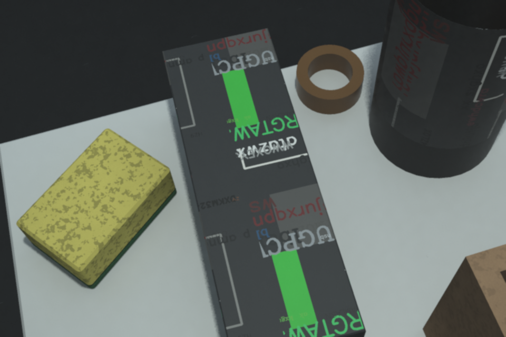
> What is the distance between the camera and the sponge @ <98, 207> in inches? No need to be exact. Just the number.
17
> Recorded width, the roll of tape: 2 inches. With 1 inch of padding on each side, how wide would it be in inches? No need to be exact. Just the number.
4
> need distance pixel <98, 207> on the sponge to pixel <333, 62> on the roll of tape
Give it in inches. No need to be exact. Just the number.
9
